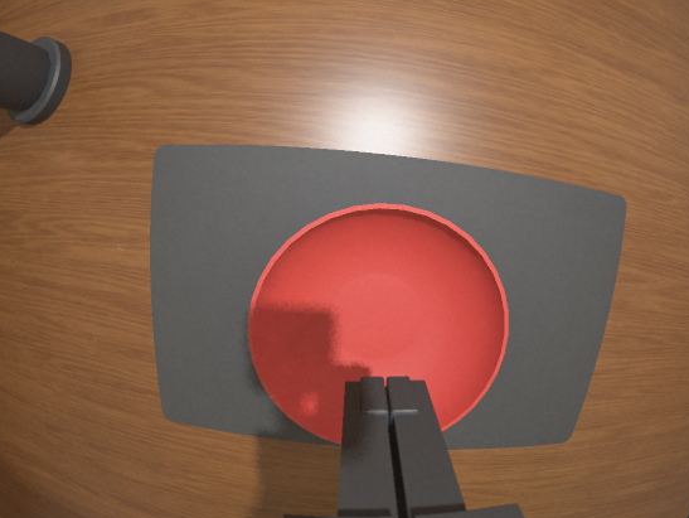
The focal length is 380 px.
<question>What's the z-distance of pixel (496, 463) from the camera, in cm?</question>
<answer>31.9</answer>
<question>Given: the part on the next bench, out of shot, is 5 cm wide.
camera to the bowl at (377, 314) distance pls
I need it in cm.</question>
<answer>29.1</answer>
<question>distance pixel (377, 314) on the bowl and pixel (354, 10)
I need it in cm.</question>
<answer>24.6</answer>
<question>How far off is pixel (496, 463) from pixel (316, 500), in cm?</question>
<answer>18.9</answer>
